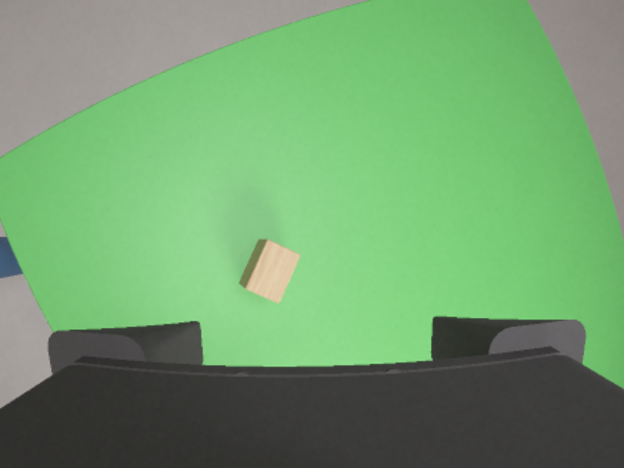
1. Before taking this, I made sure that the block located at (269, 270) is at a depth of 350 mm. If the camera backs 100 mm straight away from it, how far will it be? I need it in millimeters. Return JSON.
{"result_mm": 450}
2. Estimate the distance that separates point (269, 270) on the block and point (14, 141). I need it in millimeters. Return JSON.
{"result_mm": 1237}
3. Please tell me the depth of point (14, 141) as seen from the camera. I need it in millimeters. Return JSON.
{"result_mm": 1088}
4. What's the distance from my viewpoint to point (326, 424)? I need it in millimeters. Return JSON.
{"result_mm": 63}
